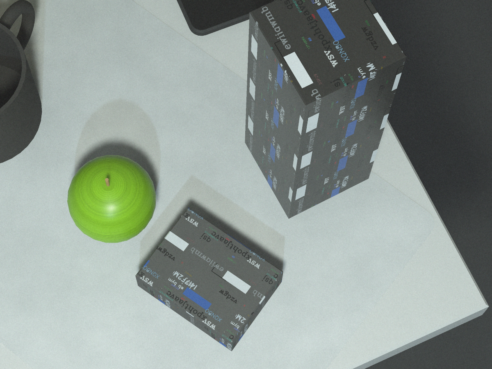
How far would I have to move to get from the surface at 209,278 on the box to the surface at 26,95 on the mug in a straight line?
18.9cm

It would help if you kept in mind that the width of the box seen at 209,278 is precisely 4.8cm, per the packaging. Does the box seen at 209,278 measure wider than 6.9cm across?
no

